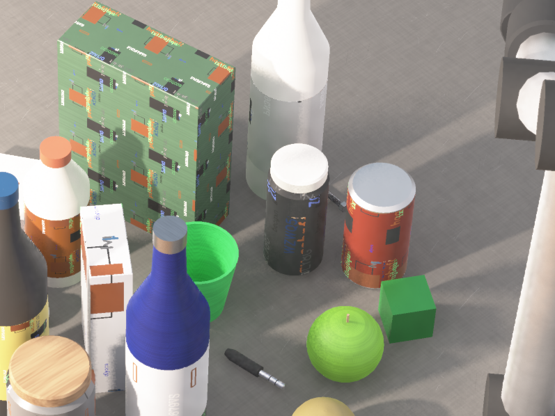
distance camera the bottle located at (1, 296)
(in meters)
2.56 m
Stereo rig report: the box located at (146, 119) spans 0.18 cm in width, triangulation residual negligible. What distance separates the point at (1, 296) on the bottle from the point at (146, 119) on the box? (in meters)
0.28 m
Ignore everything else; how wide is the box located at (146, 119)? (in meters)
That 0.18 cm doesn't fit this picture. I'd estimate 0.18 m.
